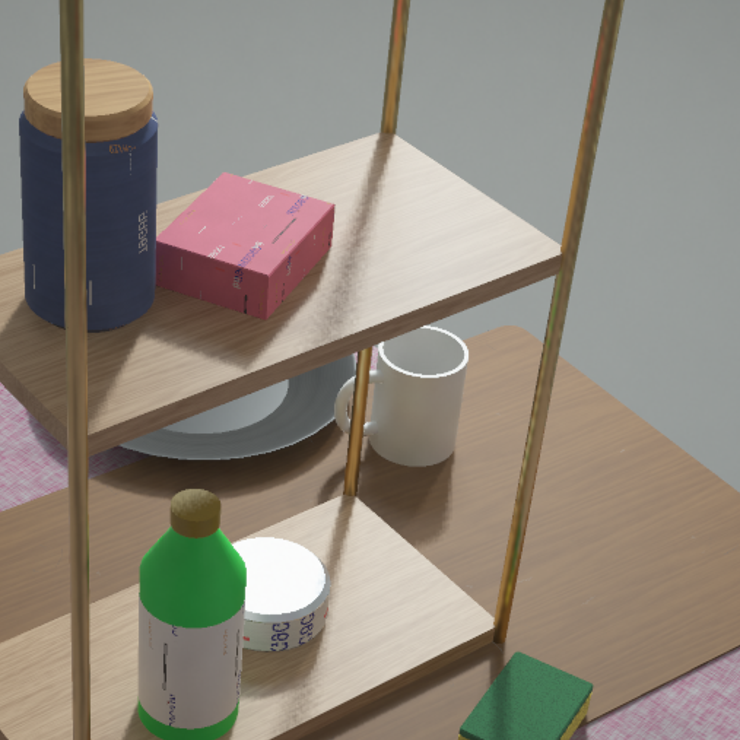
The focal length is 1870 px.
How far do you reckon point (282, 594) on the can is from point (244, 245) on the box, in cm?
30.1 cm
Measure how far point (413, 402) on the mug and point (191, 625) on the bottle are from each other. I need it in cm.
35.4 cm
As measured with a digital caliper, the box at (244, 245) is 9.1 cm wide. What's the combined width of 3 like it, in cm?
27.3 cm
